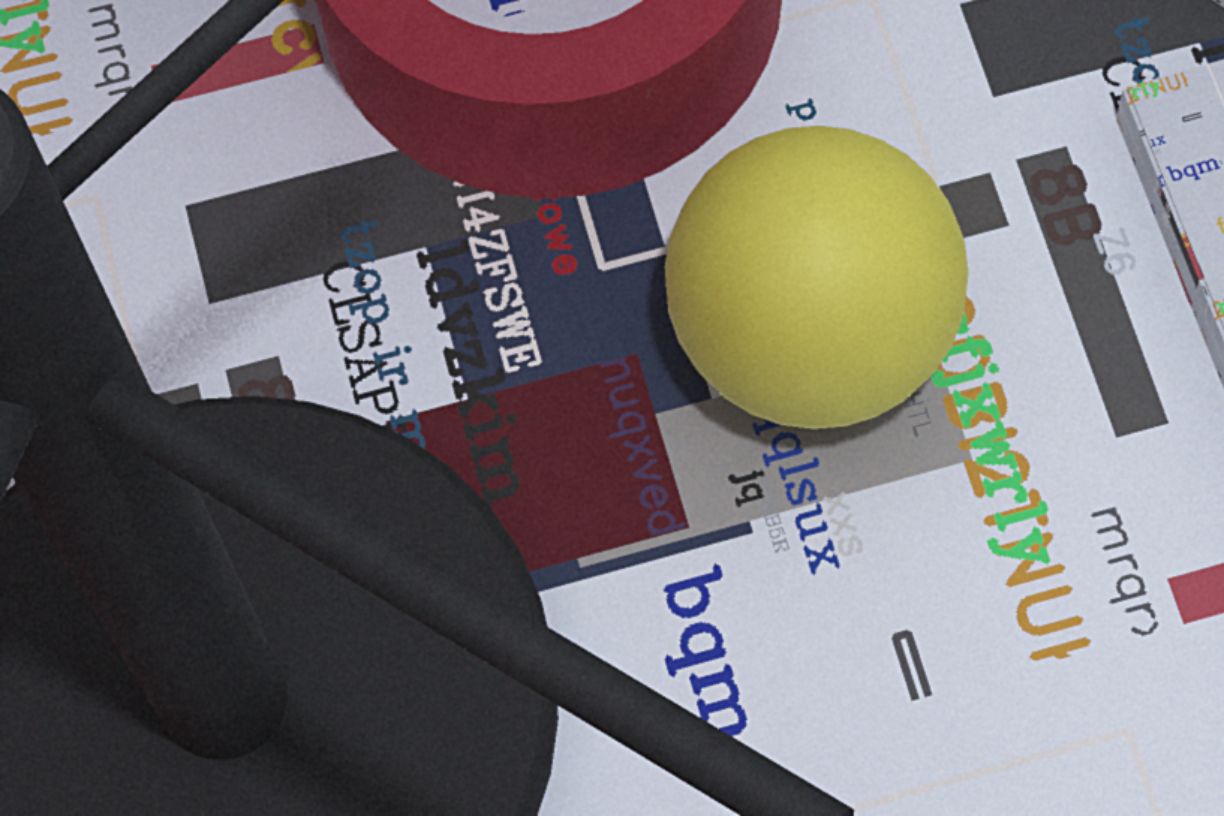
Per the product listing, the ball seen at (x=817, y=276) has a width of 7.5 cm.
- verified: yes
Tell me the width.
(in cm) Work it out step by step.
Actual size = 7.5 cm (given)
So the width is 7.5 cm.
